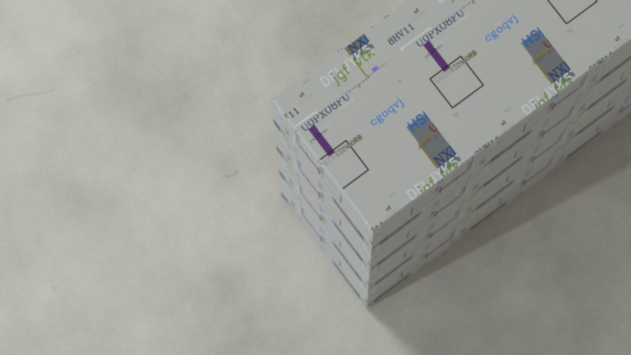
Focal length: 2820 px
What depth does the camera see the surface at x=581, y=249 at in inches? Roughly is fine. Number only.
47
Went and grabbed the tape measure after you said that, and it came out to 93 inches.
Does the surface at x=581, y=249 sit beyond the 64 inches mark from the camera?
yes
